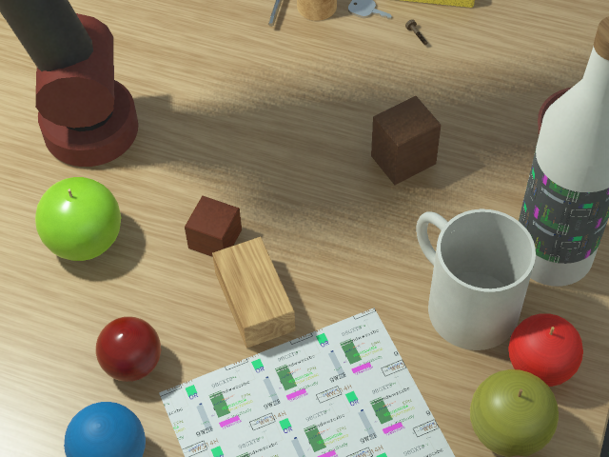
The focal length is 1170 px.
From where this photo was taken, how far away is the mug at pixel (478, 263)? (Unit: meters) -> 1.076 metres
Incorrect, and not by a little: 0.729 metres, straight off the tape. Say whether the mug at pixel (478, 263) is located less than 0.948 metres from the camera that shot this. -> yes
